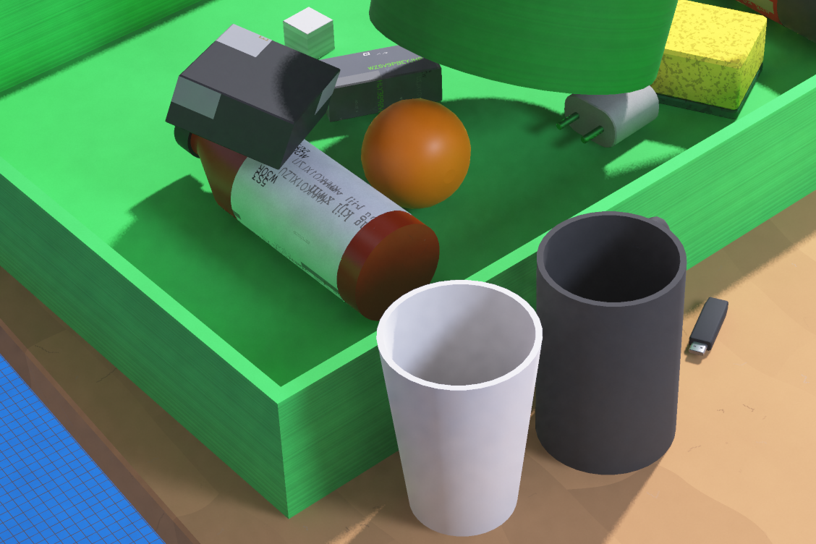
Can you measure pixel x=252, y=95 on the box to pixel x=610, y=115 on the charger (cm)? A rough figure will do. 22 cm
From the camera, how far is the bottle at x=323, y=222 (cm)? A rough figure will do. 110 cm
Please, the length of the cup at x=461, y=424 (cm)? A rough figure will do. 12 cm
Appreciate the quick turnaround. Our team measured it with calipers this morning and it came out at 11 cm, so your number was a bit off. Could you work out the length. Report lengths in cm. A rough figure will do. 11 cm
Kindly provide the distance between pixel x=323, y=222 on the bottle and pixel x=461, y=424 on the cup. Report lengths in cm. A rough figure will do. 18 cm
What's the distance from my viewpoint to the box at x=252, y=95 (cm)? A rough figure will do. 103 cm
